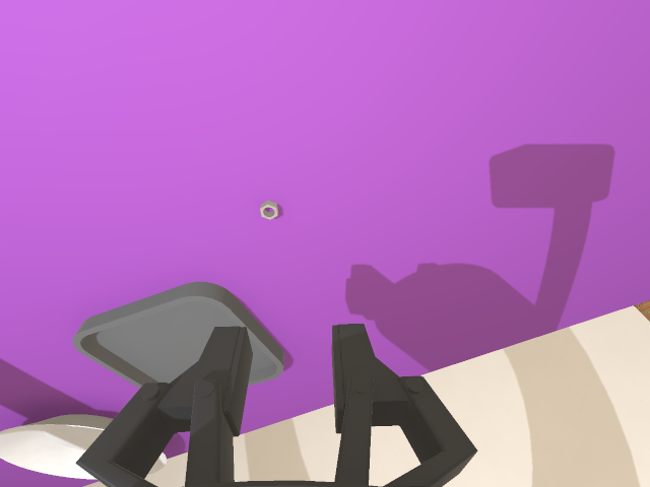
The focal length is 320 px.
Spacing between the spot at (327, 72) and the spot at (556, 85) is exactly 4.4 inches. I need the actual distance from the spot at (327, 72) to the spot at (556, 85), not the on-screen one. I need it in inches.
4.4

